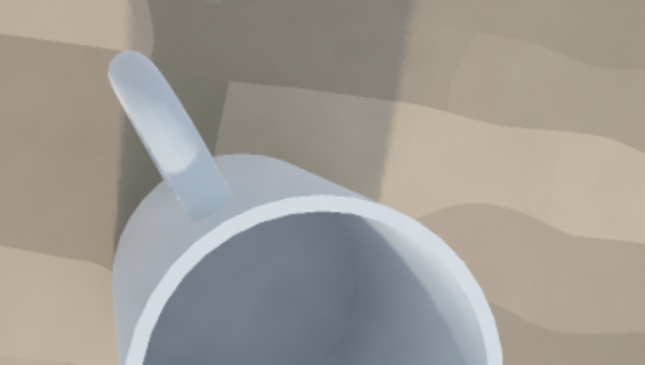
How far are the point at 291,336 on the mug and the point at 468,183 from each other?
About 69 mm
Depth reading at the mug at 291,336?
About 308 mm
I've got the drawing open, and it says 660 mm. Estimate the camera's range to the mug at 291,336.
660 mm
